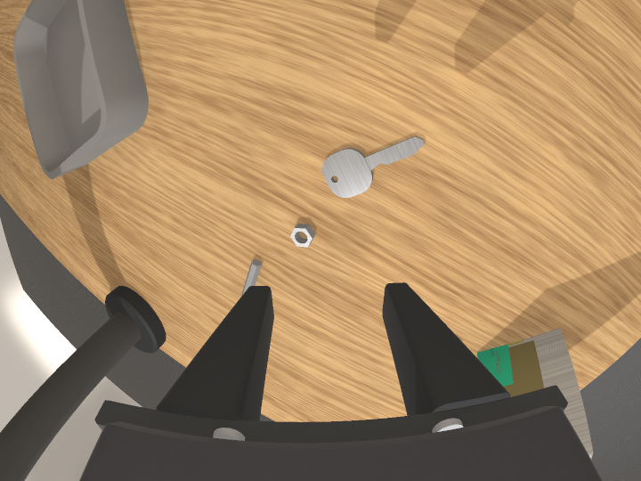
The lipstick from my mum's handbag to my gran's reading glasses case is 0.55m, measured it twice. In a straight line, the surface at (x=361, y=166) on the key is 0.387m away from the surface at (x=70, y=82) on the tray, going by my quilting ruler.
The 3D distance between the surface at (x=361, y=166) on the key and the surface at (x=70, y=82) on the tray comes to 0.387m.
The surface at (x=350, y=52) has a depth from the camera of 0.197m.
